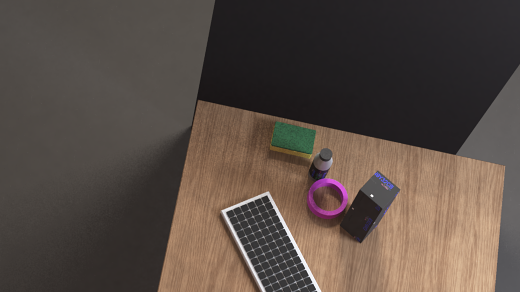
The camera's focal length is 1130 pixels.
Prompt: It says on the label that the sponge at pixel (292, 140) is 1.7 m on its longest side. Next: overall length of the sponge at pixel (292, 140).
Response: It looks closer to 0.11 m, so I'd double-check that 1.7 m.

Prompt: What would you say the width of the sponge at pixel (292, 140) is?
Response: 0.07 m

